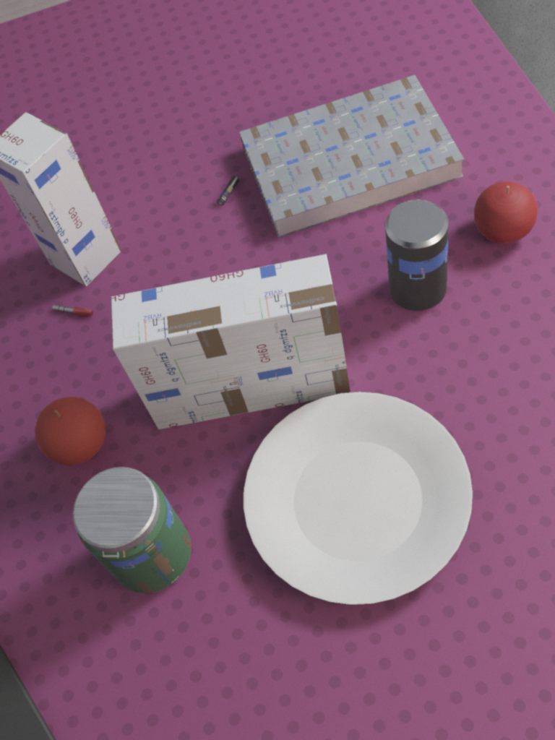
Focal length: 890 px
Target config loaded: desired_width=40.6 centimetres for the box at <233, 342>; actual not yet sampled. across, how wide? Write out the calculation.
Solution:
Depth ≈ 86.8 cm
Edges: (123, 366), (339, 323)
Size in pixels = sqrt((339 - 123)^2 + (366 - 323)^2) = 220 px
Actual size = depth * size in pixels / focal length = 86.8 * 220 / 890 = 21.5 cm
